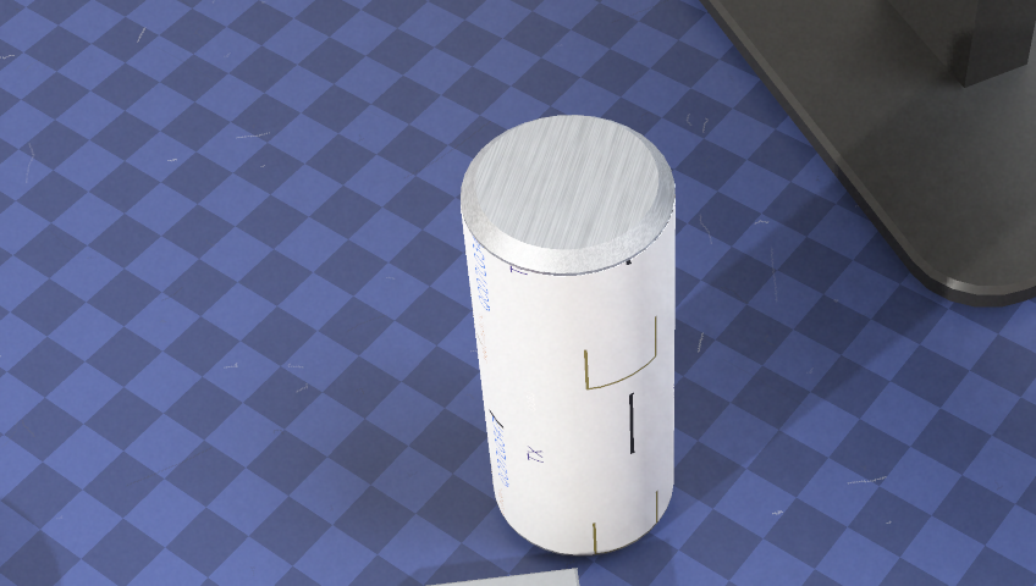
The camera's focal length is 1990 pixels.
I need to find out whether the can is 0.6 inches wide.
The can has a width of 2 inches.
